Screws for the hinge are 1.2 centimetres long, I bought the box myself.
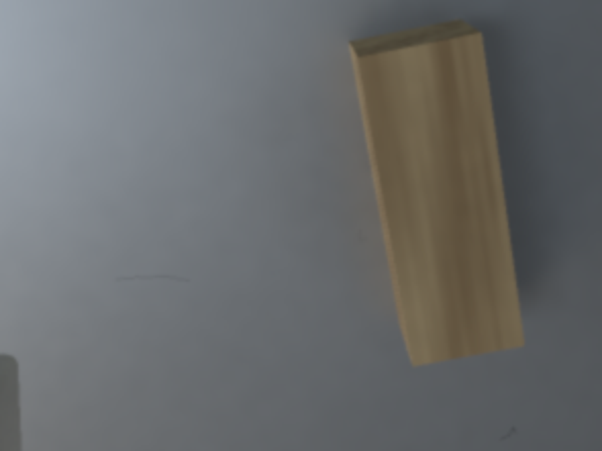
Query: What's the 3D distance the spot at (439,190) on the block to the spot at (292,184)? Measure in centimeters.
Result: about 4 cm
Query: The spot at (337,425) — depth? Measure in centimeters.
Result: about 25.6 cm
